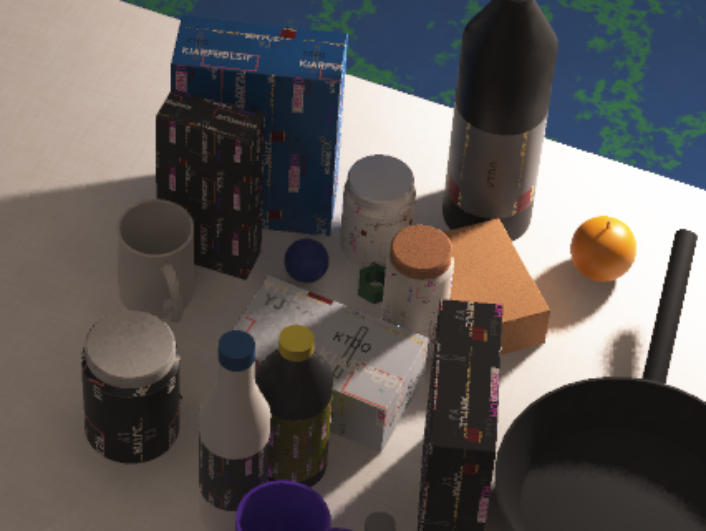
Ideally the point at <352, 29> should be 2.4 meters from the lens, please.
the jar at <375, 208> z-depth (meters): 2.3
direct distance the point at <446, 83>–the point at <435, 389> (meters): 1.5
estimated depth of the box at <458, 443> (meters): 2
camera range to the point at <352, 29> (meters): 3.5
